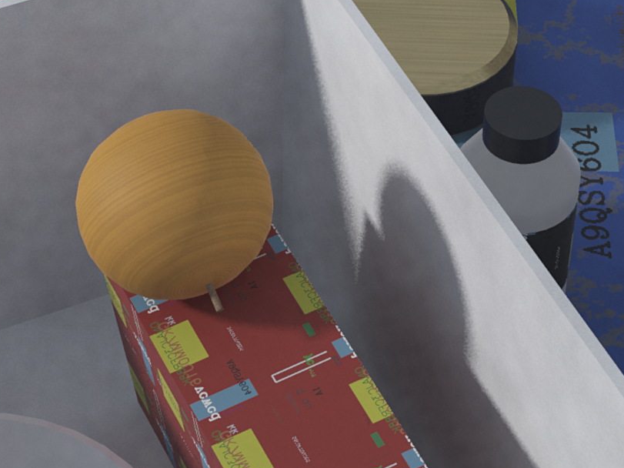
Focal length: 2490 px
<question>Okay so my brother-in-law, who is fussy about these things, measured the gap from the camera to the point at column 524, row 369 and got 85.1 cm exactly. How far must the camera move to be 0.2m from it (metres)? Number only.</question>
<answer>0.651</answer>
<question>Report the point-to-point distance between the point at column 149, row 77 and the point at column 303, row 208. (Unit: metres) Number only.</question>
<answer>0.098</answer>
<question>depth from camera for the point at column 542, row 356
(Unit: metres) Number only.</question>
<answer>0.833</answer>
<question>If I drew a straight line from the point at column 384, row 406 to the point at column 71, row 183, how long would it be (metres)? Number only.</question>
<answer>0.191</answer>
